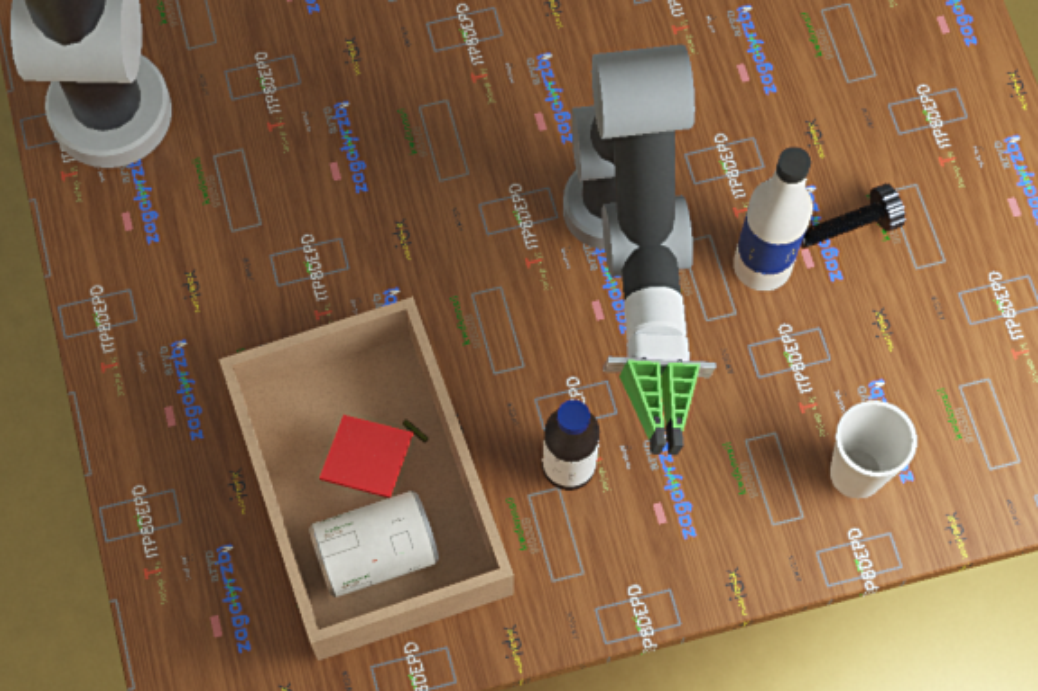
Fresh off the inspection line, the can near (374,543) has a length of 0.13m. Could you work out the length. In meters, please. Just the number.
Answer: 0.13
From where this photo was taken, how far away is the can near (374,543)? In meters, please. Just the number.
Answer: 2.18
